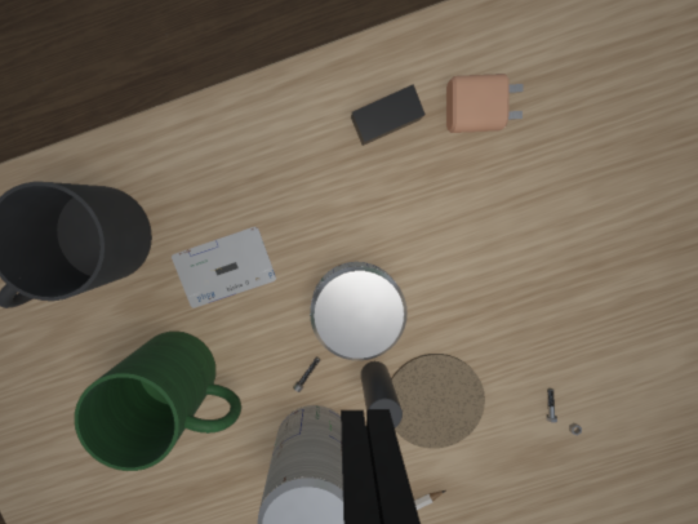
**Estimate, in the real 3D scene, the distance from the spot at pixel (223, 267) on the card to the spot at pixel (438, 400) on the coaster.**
The 3D distance between the spot at pixel (223, 267) on the card and the spot at pixel (438, 400) on the coaster comes to 242 mm.

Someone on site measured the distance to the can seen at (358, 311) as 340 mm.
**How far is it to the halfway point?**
That comes to 170 mm.

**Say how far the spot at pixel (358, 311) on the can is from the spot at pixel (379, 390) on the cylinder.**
Measured in 3D, the distance from the spot at pixel (358, 311) on the can to the spot at pixel (379, 390) on the cylinder is 67 mm.

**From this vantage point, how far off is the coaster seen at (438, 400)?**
Relative to the camera, the coaster seen at (438, 400) sits at a depth of 389 mm.

